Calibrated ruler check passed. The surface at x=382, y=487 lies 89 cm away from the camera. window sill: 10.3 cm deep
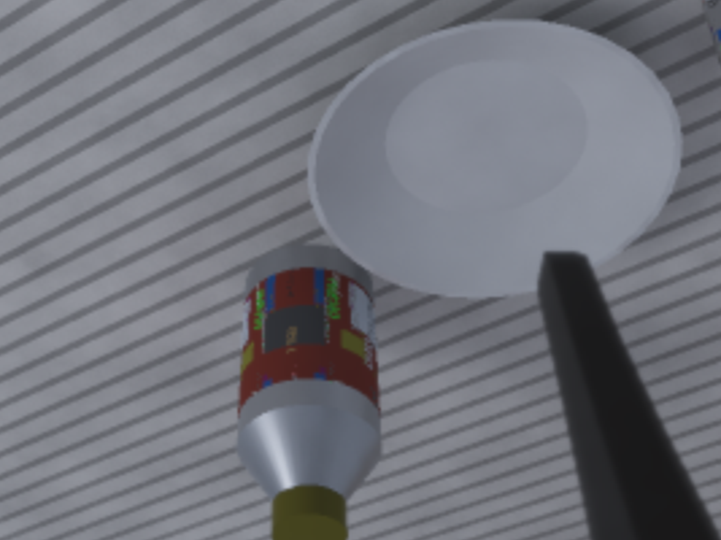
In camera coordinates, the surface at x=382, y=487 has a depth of 89 cm.
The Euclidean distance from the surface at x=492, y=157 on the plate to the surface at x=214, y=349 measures 23.5 cm.
